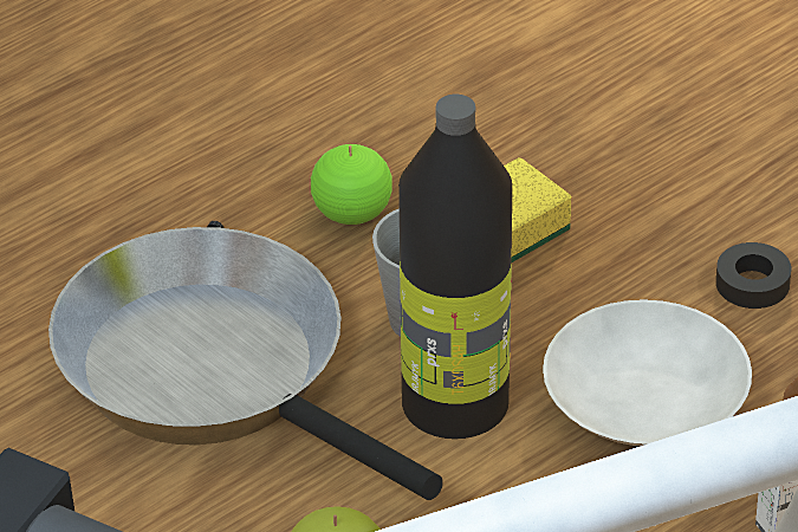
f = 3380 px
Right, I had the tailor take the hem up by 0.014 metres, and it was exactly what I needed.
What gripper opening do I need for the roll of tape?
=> about 0.06 metres
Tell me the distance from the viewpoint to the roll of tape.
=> about 2.84 metres
